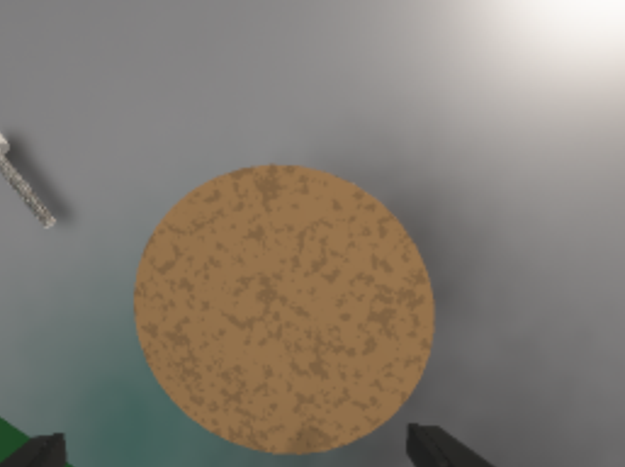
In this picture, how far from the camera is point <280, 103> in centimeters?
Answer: 15.5 cm
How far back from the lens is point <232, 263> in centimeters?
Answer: 15.9 cm
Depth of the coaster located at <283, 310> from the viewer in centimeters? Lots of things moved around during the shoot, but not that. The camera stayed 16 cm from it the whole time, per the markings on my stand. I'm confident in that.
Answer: 16 cm
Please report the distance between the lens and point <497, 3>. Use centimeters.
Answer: 14.8 cm
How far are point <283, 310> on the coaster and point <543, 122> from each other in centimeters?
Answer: 9.1 cm
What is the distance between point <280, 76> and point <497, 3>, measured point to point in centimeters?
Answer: 6 cm
